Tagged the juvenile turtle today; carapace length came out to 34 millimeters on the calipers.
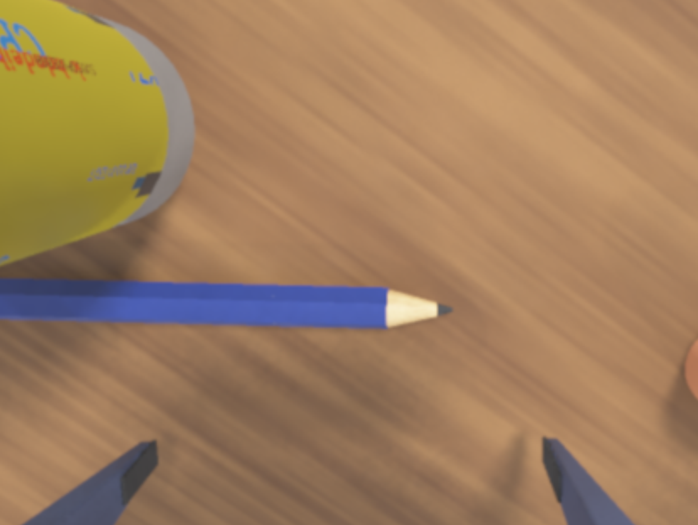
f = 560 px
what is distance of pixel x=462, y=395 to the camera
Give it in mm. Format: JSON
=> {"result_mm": 151}
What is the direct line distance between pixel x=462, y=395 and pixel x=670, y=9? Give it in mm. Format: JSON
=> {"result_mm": 110}
